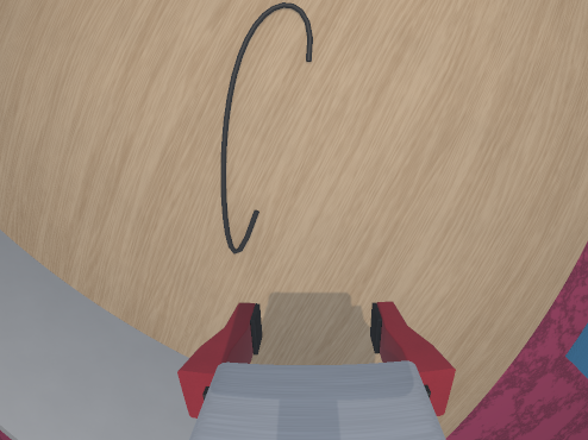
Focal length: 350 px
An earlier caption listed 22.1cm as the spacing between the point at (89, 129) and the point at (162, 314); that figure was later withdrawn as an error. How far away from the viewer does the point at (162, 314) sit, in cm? 40.2 centimeters
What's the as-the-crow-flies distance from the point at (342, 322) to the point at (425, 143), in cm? 22 centimeters
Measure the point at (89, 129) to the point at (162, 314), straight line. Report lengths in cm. 24 centimeters
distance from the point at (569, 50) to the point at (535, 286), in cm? 29.9 centimeters
